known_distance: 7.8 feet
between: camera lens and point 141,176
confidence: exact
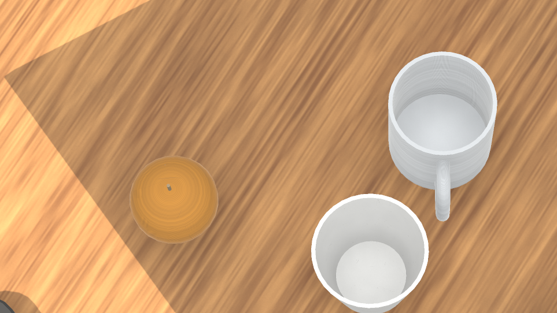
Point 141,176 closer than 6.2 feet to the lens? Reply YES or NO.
NO

